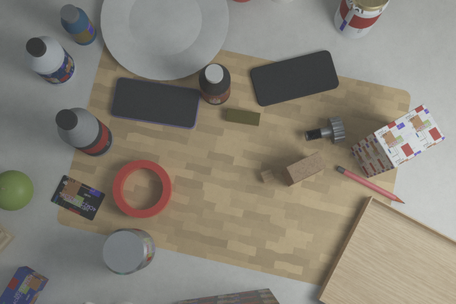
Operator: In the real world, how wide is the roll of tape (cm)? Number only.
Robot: 10.6
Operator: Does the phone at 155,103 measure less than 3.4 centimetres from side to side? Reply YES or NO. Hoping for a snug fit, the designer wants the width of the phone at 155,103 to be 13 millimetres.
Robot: NO
